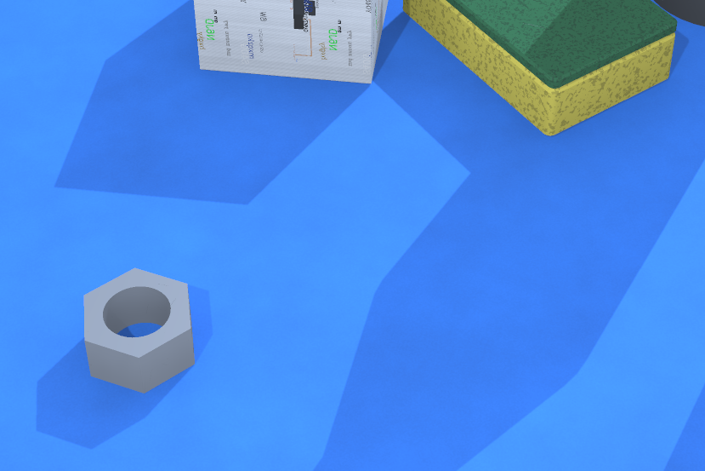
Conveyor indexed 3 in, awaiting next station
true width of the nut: 1.5 in
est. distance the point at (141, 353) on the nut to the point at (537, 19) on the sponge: 9.3 in
